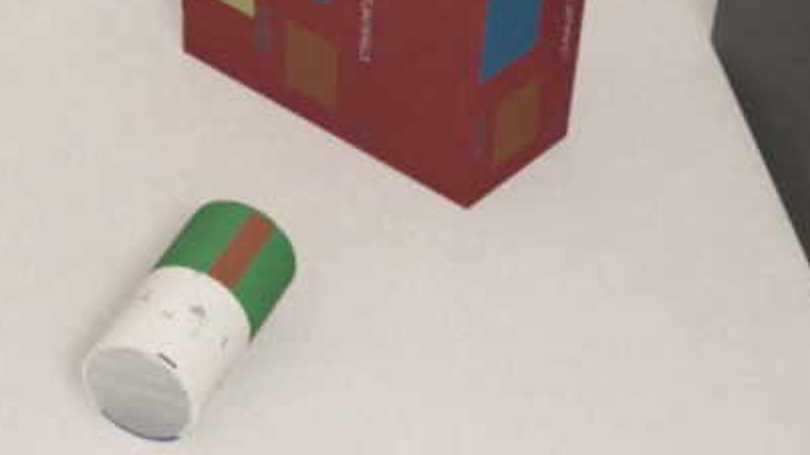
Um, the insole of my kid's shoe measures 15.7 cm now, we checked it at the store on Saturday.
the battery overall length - 5.6 cm.
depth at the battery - 41.4 cm.
